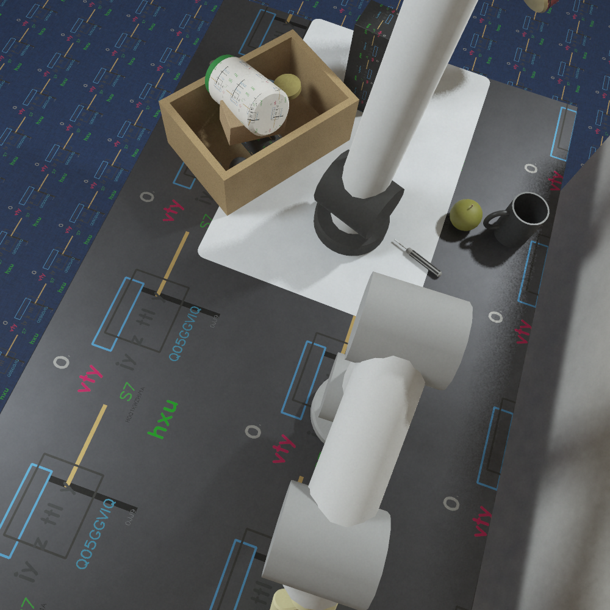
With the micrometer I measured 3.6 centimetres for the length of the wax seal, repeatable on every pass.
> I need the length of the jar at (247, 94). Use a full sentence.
Along its longest axis, the jar at (247, 94) measures 16.6 centimetres.
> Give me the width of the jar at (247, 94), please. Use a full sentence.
In reality, the jar at (247, 94) is 7.9 centimetres wide.
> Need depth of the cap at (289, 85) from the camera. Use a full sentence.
The z-distance from the camera to the cap at (289, 85) is 112.6 centimetres.
